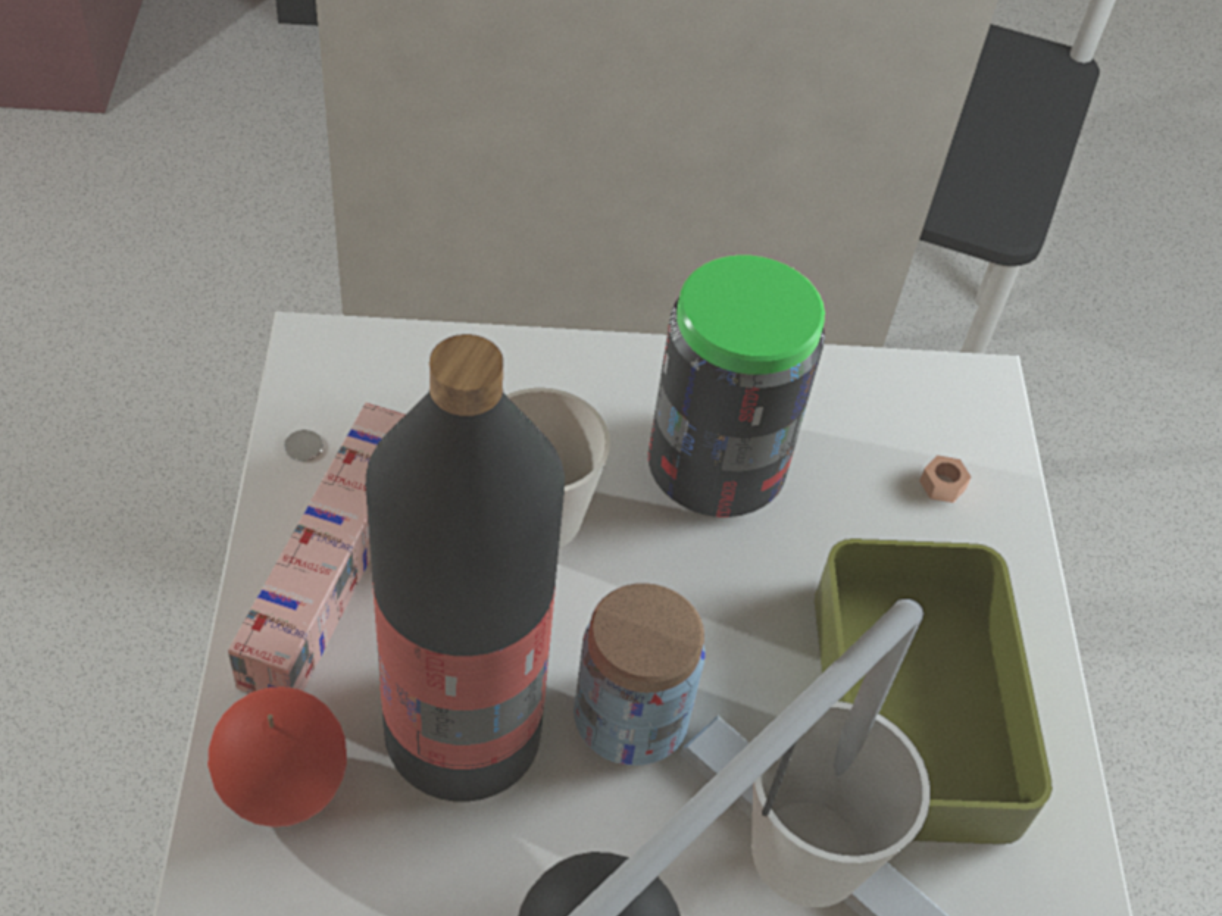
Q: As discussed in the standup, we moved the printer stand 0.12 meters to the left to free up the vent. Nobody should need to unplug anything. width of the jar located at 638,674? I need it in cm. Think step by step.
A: Distance ~ 79.3 cm
Endpoints: (580, 665), (698, 682)
Apparent size = sqrt((698 - 580)**2 + (682 - 665)**2) = 119 px
Focal length ~ 1530 px
Physical size = distance * apparent size / focal length = 79.3 * 119 / 1530 = 6.2 cm
